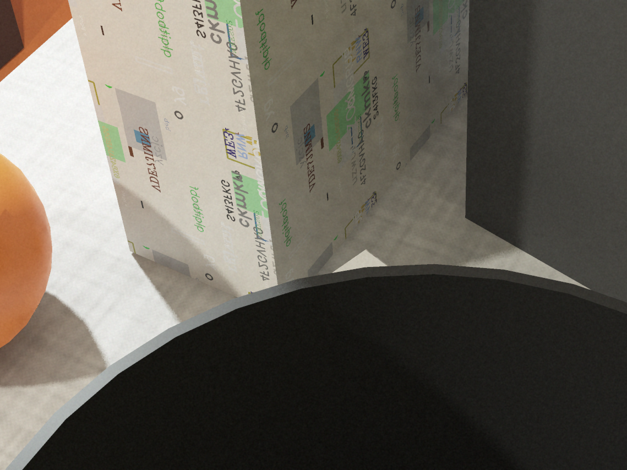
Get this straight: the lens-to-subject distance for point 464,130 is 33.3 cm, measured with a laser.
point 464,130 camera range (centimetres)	33.3
